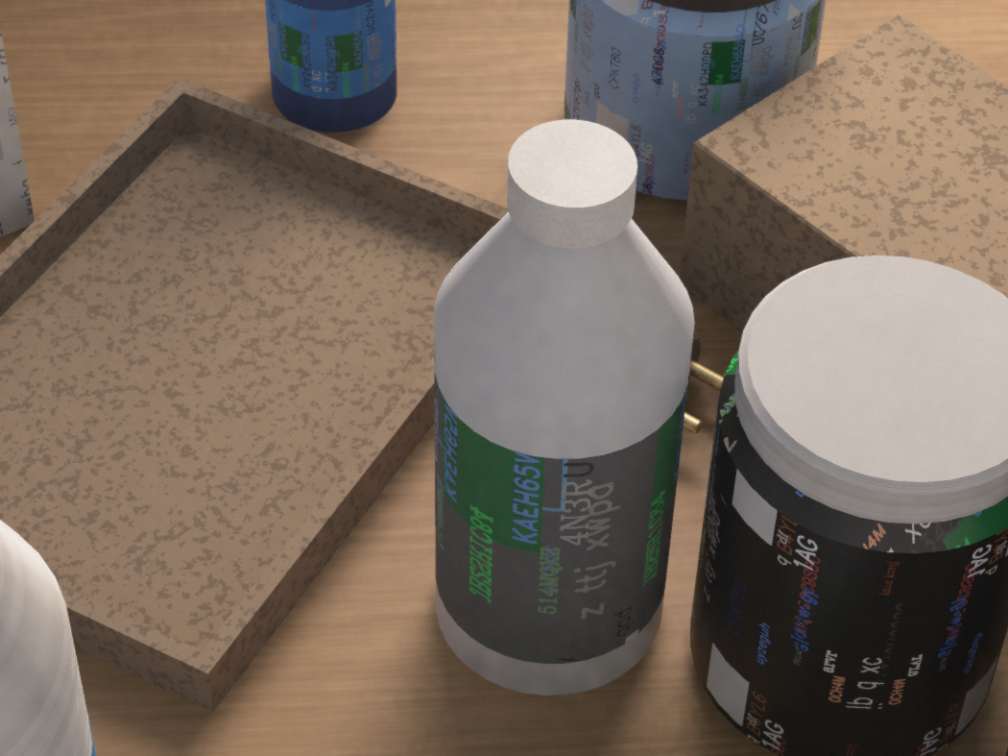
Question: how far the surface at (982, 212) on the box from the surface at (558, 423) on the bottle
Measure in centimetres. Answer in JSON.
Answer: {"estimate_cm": 19}

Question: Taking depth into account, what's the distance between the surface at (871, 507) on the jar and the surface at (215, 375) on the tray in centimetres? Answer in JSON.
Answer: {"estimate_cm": 24.6}

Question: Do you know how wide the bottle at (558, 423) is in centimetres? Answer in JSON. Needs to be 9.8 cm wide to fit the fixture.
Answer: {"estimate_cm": 6.2}

